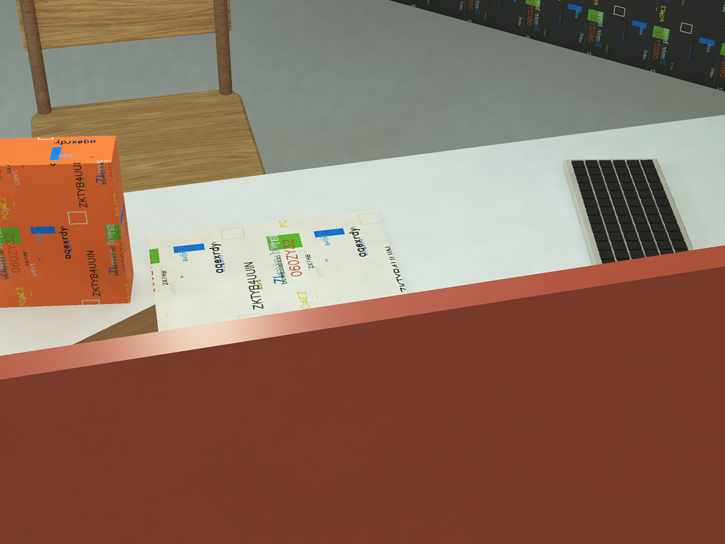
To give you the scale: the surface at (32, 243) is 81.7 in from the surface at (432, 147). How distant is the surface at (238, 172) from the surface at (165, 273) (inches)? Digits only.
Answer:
36.7
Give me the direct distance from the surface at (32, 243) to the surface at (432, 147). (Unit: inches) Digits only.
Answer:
81.7
